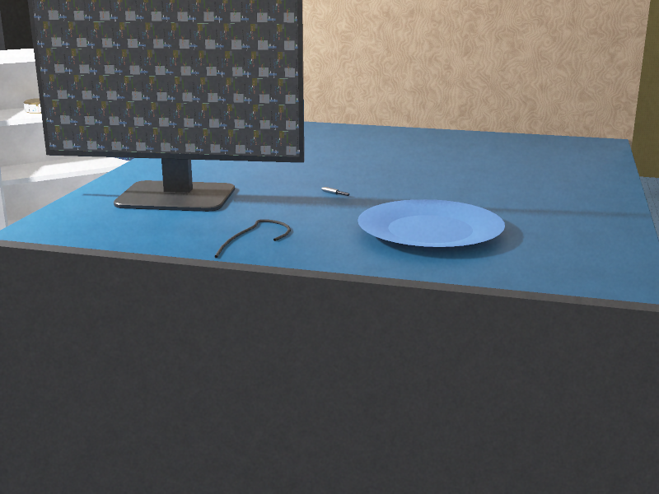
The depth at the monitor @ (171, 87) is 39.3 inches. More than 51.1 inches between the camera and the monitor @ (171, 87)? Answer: Nope
